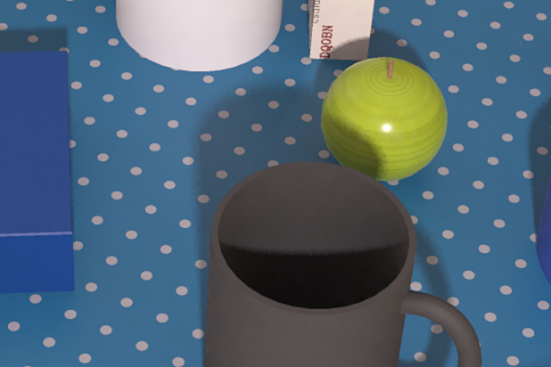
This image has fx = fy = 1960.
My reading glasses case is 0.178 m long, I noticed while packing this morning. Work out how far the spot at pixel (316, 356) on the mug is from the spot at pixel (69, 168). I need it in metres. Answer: 0.183
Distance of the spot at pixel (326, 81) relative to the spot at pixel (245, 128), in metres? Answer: 0.056
